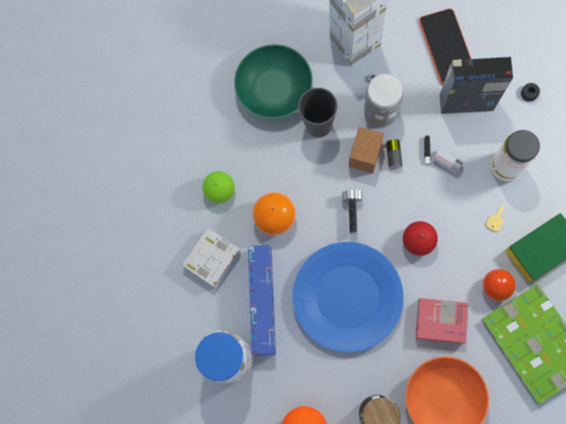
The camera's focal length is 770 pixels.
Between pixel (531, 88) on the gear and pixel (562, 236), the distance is 0.29 m.
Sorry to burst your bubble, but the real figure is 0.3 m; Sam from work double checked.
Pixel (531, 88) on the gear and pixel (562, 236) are 0.3 m apart.
